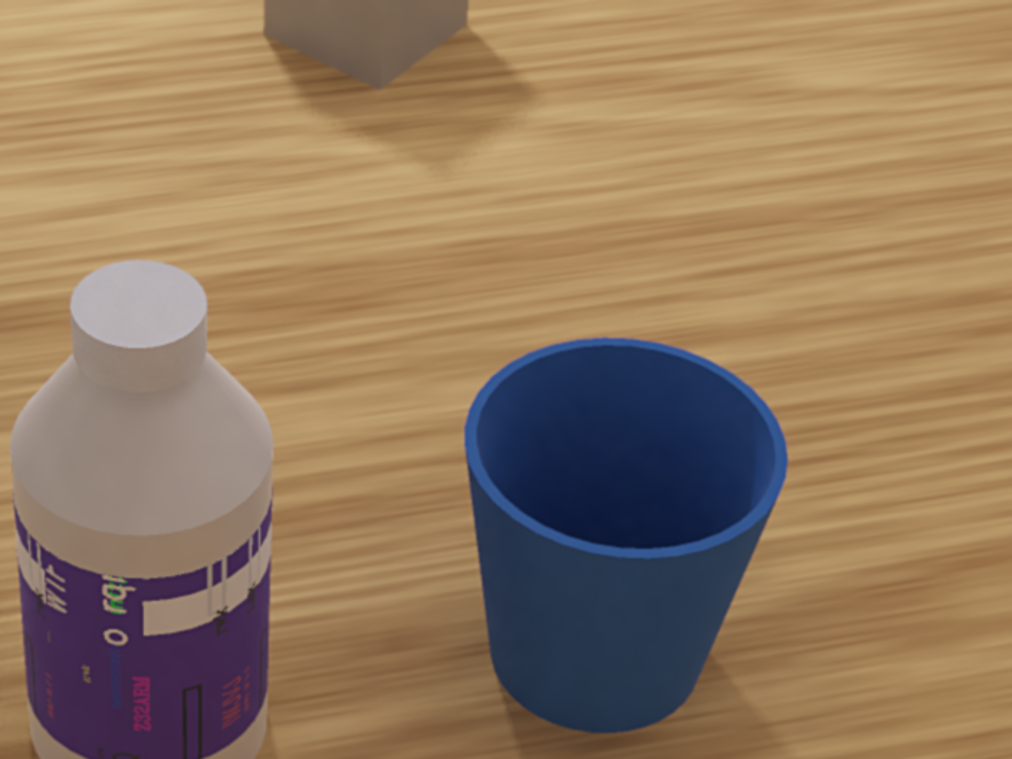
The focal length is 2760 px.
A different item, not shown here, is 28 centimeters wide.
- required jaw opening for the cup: 7.2 centimeters
